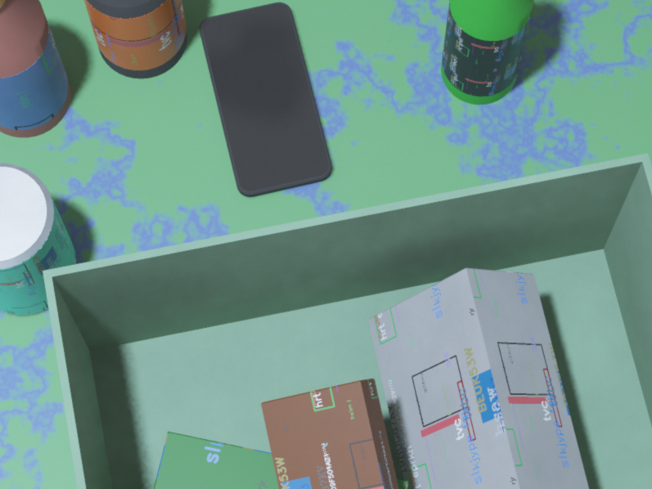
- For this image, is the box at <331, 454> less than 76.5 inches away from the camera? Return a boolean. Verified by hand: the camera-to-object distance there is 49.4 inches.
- true
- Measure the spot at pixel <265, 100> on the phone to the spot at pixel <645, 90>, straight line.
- I get 13.3 inches.
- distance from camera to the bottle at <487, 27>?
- 54.6 inches.
